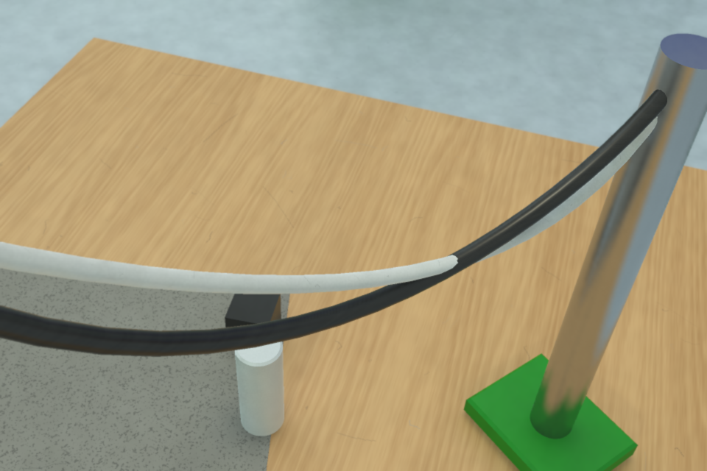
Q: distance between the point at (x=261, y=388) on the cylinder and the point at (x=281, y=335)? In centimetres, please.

The distance from the point at (x=261, y=388) on the cylinder to the point at (x=281, y=335) is 21 centimeters.

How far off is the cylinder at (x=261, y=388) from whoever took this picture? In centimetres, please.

The camera is separated from the cylinder at (x=261, y=388) by 46.5 centimeters.

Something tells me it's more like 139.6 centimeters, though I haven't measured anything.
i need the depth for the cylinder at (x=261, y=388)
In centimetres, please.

The range from the camera to the cylinder at (x=261, y=388) is 46.5 centimeters.

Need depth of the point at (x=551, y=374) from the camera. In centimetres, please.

The camera sees the point at (x=551, y=374) at a depth of 46.2 centimeters.

